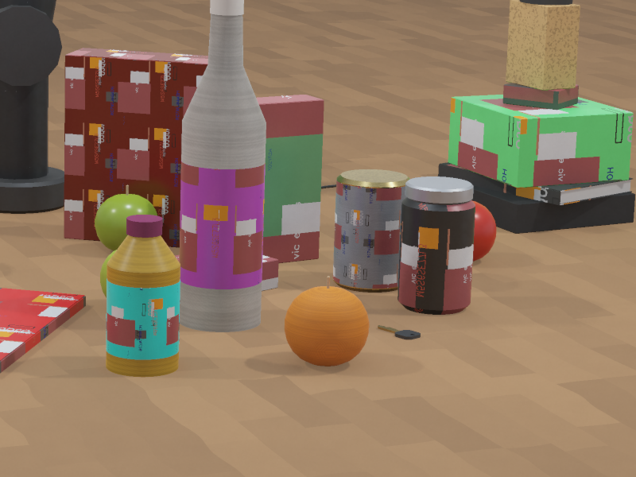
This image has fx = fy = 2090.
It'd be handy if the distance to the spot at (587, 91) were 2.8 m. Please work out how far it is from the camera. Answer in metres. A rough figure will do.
Somewhere near 3.4 m.
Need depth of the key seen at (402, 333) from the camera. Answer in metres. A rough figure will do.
The depth is 1.9 m.
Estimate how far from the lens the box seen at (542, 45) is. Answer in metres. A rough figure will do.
Depth: 2.4 m.
